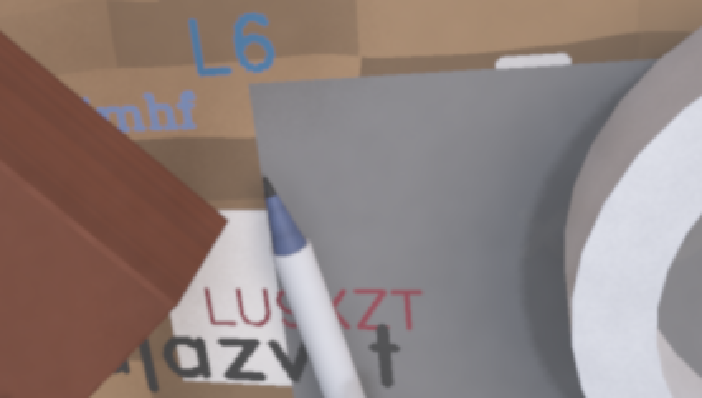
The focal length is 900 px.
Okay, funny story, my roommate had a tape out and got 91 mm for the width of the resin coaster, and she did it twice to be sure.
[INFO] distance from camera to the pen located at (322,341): 181 mm
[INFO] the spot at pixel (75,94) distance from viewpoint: 173 mm
